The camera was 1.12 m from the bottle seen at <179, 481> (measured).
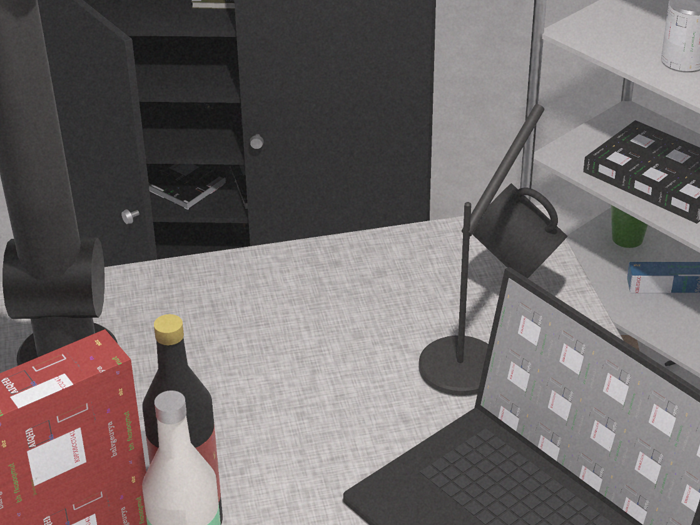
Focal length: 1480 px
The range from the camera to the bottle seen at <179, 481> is 1.12 m.
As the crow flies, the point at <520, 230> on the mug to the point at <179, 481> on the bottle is 0.49 m.
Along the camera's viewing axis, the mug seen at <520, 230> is 1.46 m out.
